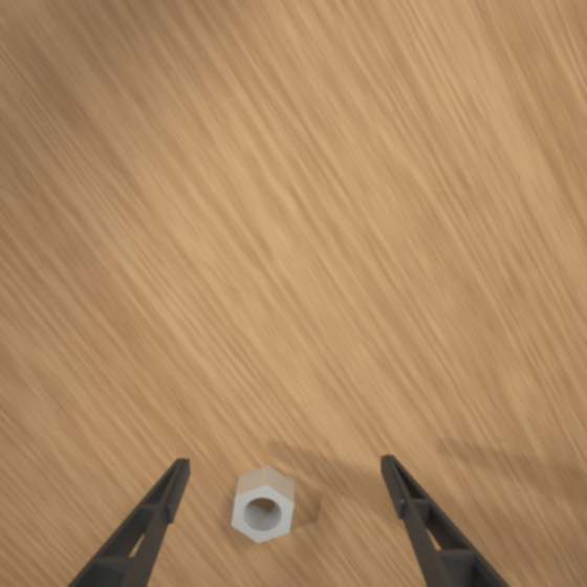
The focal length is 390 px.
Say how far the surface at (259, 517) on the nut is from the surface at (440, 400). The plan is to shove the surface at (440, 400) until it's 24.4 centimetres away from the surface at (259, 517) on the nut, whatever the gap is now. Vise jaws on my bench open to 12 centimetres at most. 9.8 centimetres.
